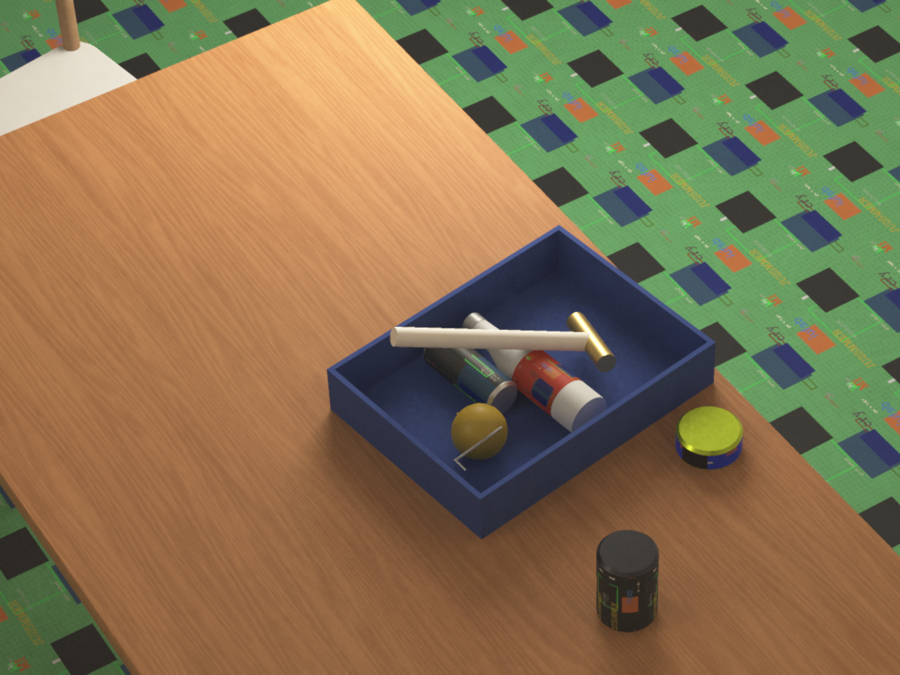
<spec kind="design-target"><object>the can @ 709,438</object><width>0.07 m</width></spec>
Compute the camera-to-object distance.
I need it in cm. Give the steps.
Real size: about 8.4 cm
Edge pixels: (675, 438), (742, 438)
Size in pixels = 742 - 675 = 67 px
Focal length: about 2830 px
Depth = focal length * real size / size in pixels = 2830 * 8.4 / 67 = 354.8 cm
